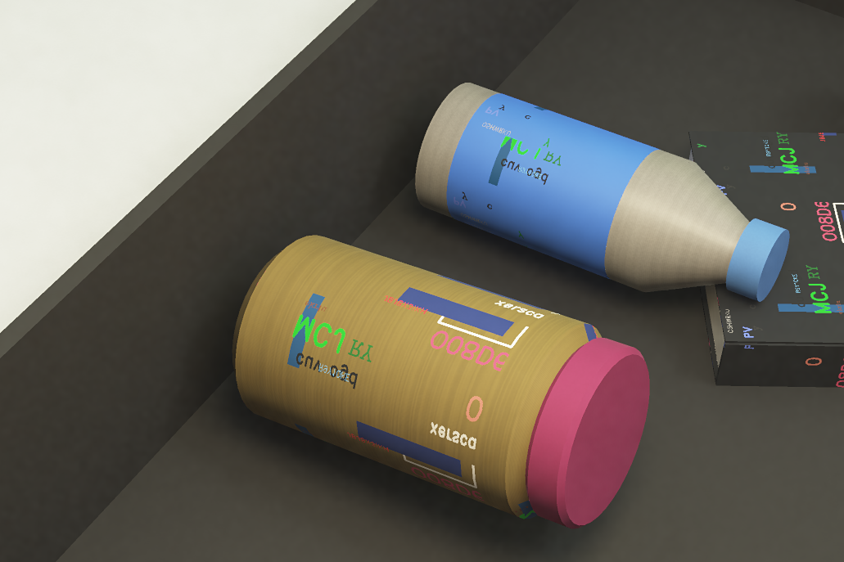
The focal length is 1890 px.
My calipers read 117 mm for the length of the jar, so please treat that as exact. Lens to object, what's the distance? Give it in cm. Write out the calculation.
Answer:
Real size = 11.7 cm, as given
Edge pixels: (238, 315), (637, 448)
Apparent size = √((637 - 238)² + (448 - 315)²) = 421 px
Depth = focal length · real size / apparent size = 1890 · 11.7 / 421 = 52.5 cm
